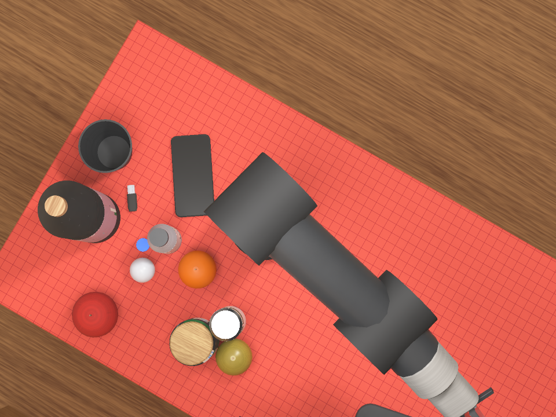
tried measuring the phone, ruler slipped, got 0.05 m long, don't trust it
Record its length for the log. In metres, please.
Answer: 0.14
